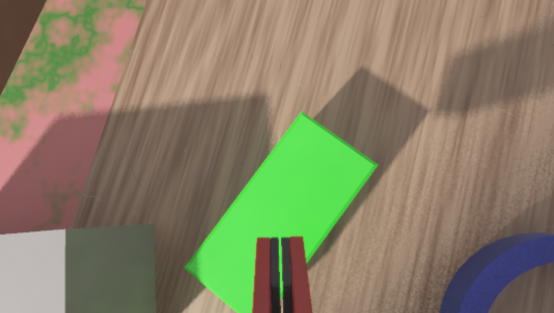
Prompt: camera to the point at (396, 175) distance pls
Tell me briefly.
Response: I'd estimate 20.9 cm.

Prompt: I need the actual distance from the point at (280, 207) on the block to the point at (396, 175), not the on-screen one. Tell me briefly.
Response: It's about 6.8 cm.

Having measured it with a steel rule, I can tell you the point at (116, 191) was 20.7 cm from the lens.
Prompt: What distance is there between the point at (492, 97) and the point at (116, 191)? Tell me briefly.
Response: I get 18.6 cm.

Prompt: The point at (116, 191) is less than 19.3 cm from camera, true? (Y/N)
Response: N.

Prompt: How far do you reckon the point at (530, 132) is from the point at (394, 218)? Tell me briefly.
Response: 7.3 cm

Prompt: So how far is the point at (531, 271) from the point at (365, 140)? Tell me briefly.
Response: I get 9 cm.

